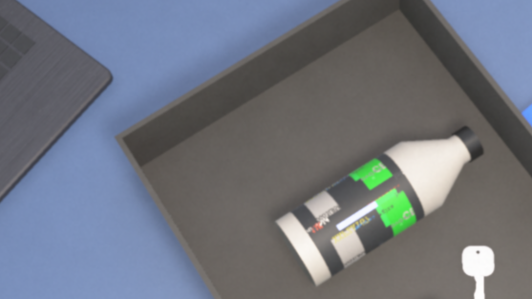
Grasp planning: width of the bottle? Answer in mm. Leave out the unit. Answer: 64
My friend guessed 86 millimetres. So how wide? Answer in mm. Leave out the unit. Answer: 64
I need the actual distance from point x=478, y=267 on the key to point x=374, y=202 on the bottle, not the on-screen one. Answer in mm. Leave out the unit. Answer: 114
